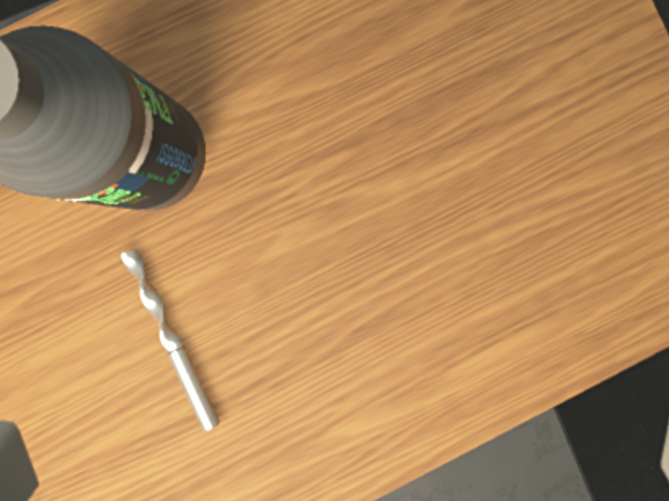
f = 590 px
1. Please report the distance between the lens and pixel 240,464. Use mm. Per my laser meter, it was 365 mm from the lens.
365
